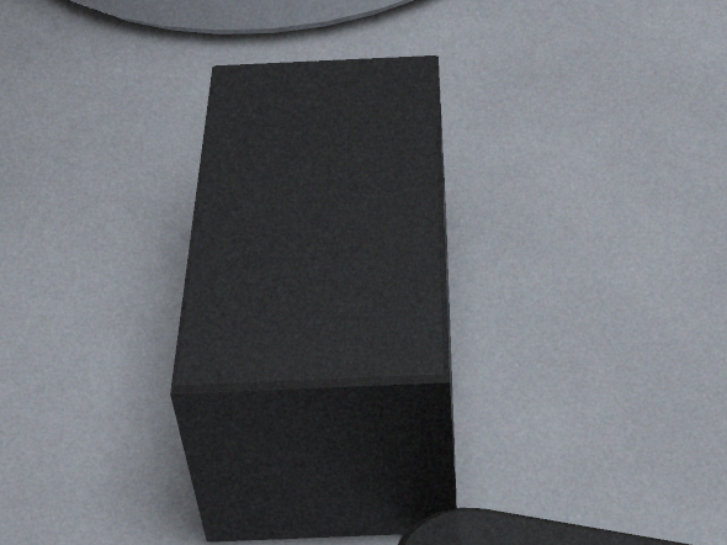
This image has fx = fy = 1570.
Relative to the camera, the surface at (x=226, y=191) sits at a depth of 23 cm.
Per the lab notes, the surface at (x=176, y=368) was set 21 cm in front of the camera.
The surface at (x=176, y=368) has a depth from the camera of 21 cm.
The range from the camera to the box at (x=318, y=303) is 22 cm.
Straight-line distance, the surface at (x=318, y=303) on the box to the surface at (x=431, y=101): 5 cm.
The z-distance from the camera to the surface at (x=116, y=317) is 27 cm.
